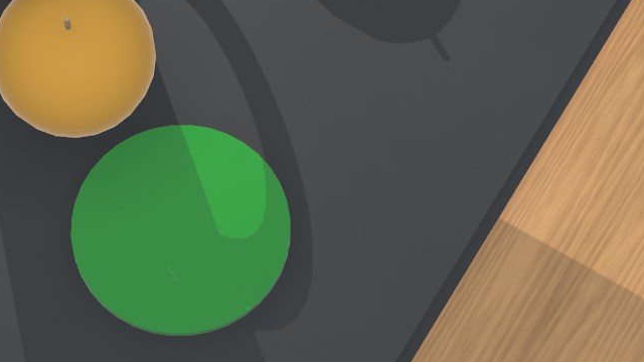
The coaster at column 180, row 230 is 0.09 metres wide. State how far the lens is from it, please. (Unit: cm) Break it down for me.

Actual size = 9.0 cm, as given
Opposite edges: (71, 230), (290, 230)
Size in pixels = 290 − 71 = 219 px
Focal length ≈ 3820 px
Distance = focal length × actual size / size in pixels = 3820 × 9.0 / 219 = 157.0 cm
